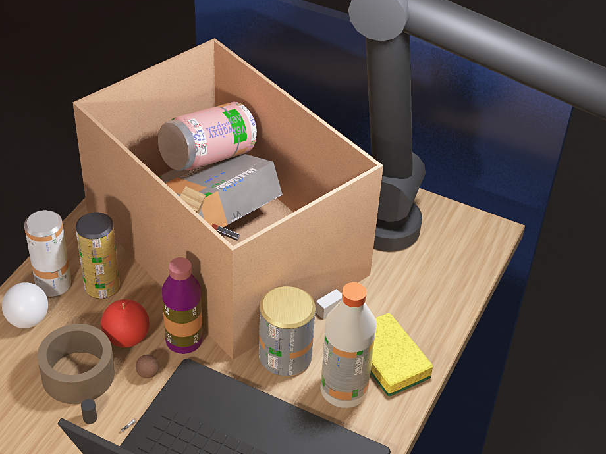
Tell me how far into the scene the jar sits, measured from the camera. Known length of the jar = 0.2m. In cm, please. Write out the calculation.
True size ≈ 20.0 cm (your figure)
Edges: (159, 150), (255, 122)
Apparent size = √((255 − 159)² + (150 − 122)²) = 100 px
Focal length ≈ 1100 px
Distance from the camera = focal length × true size ÷ apparent size = 1100 × 20.0 ÷ 100 = 220.0 cm
